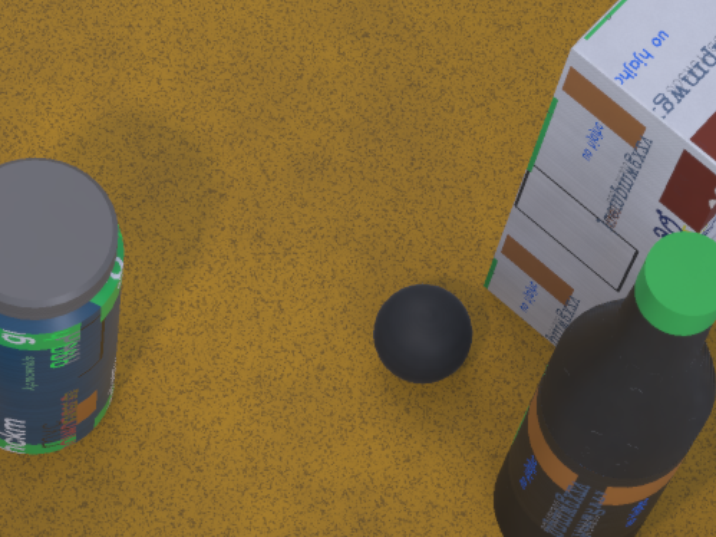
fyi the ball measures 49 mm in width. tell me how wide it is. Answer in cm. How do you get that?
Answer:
Actual span = 4.9 cm (as stated)
So the width is 4.9 cm.
